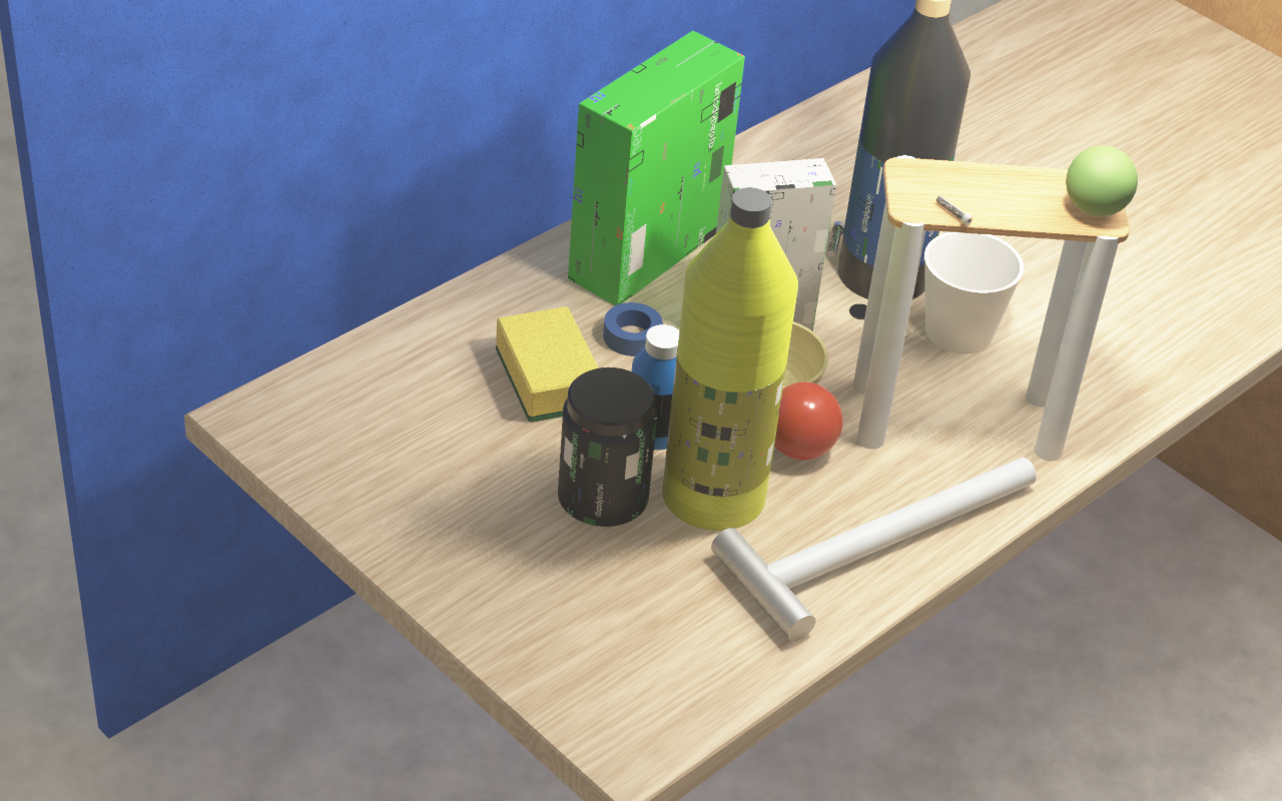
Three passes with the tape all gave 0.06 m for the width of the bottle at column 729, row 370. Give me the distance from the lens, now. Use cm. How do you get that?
Physical span = 6.0 cm (from the question)
Endpoints: (677, 352), (785, 364)
Span in the image = √((785 − 677)² + (364 − 352)²) = 109 px
Focal length ≈ 2250 px
Depth = focal length × physical span / span in the image = 2250 × 6.0 / 109 = 123.9 cm
